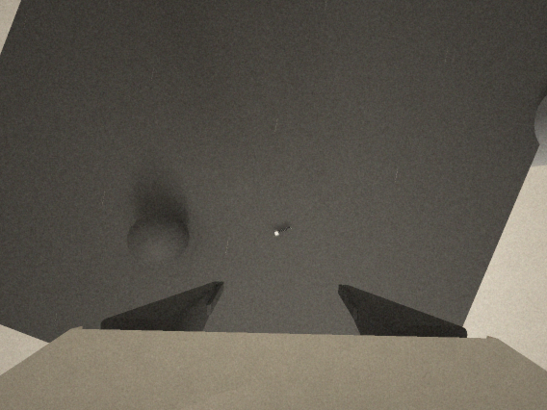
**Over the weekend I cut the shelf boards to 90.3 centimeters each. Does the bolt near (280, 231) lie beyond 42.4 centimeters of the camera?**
Nope

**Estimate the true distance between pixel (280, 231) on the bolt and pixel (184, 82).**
20 centimeters

